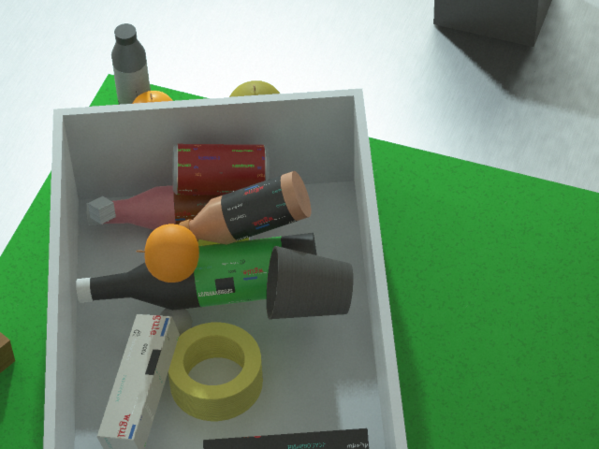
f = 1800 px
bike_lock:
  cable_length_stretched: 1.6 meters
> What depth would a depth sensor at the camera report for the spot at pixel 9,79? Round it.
3.6 meters.
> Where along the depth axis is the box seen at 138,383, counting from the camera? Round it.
2.1 meters.
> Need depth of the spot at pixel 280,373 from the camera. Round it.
2.2 meters.
